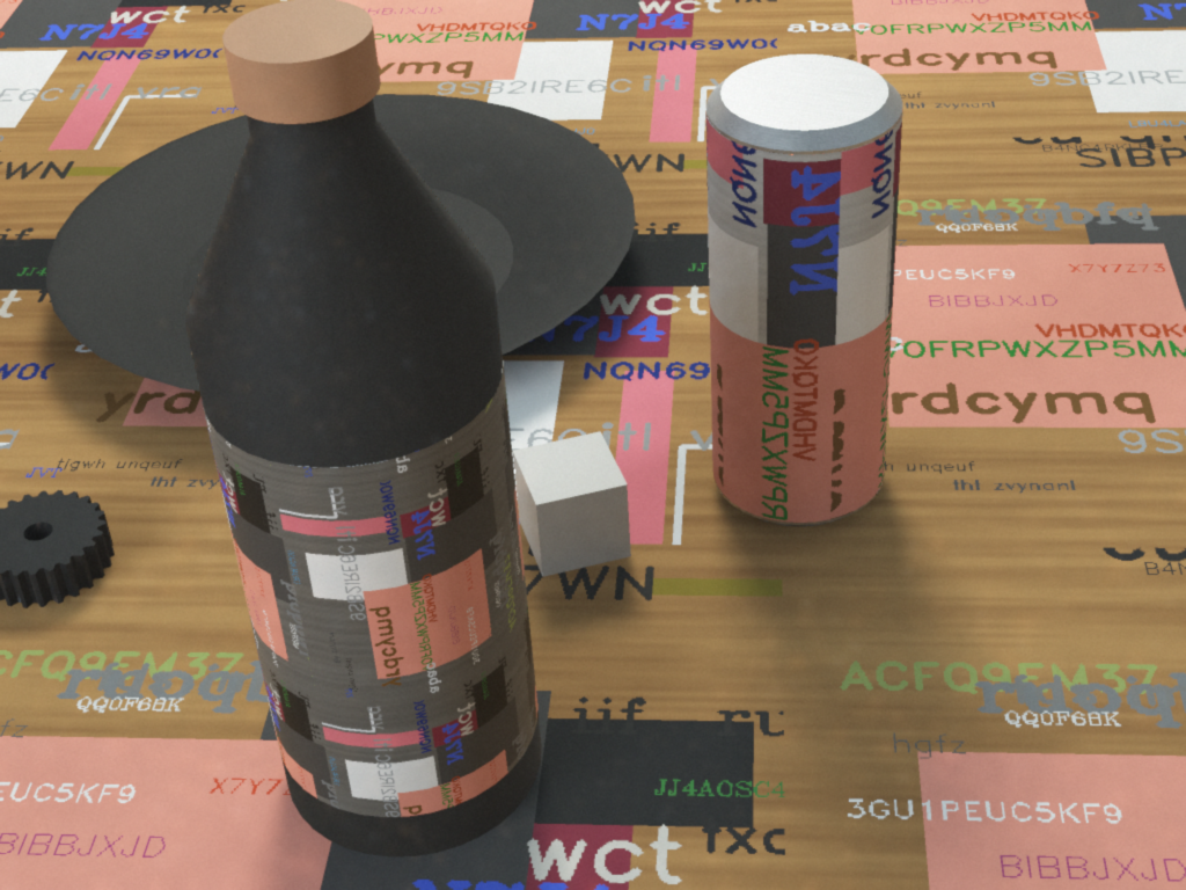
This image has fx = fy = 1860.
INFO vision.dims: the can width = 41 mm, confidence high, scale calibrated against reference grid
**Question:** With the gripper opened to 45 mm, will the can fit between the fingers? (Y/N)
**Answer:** Y

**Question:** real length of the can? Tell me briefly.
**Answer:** 111 mm.

